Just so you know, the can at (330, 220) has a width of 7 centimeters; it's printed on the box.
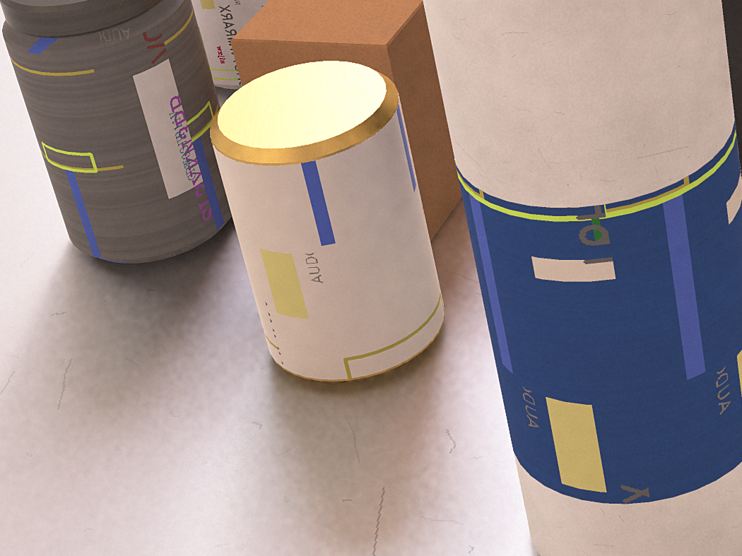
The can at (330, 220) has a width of 7 centimeters.
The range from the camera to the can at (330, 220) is 74.5 centimeters.
